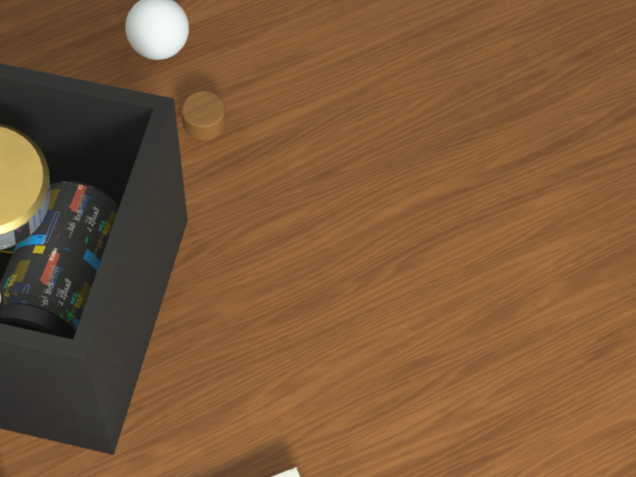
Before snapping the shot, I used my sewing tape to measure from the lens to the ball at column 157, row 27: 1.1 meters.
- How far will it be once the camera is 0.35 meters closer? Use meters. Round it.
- 0.75 meters
